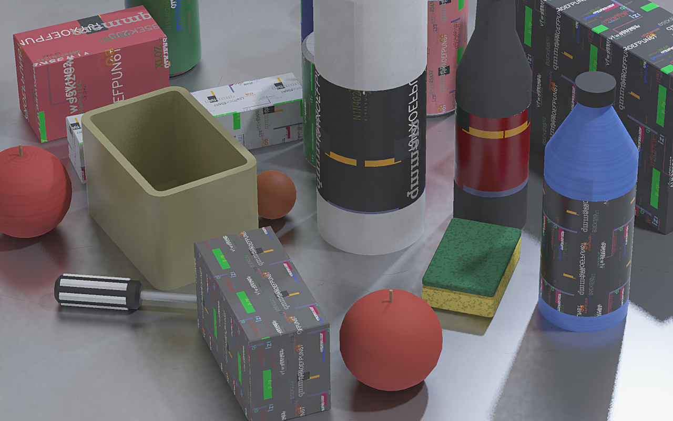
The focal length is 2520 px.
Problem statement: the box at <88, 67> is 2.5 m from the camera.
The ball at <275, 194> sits 2.4 m from the camera.
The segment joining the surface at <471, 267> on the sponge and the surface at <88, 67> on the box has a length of 0.5 m.
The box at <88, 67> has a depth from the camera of 2.5 m.
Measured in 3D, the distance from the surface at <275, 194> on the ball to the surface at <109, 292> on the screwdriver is 0.2 m.
